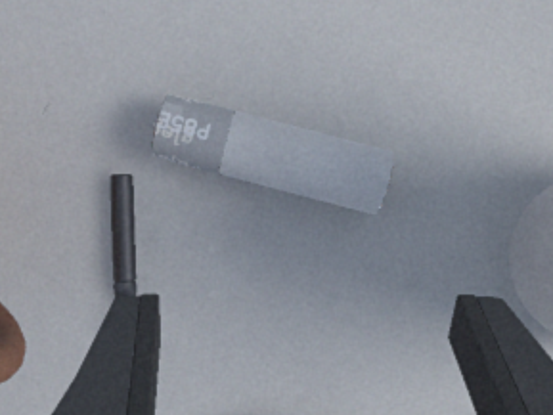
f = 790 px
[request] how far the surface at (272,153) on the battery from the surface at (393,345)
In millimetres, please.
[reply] 67
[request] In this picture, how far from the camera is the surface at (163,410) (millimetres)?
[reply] 230
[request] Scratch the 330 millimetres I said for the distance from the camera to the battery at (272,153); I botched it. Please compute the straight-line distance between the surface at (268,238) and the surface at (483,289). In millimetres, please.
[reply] 64
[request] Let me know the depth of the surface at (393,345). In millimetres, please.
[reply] 233
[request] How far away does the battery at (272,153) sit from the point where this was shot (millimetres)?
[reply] 214
